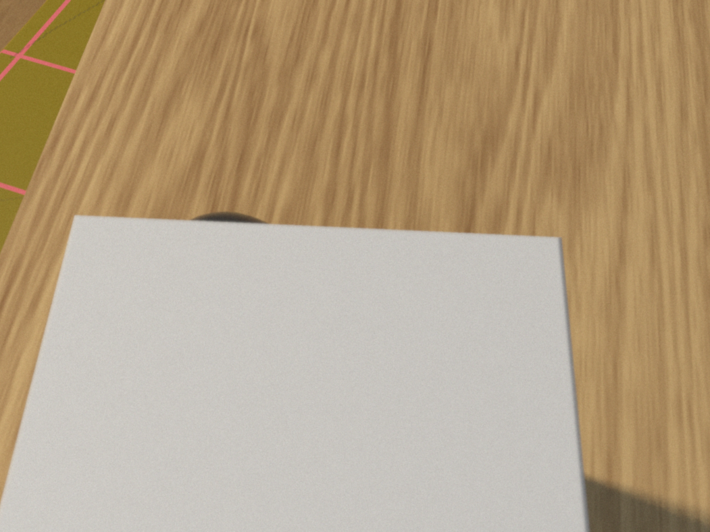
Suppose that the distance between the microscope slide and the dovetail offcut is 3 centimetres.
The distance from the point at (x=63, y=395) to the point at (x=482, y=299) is 8 centimetres.
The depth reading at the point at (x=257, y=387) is 20 centimetres.
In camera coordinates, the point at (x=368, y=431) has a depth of 20 centimetres.
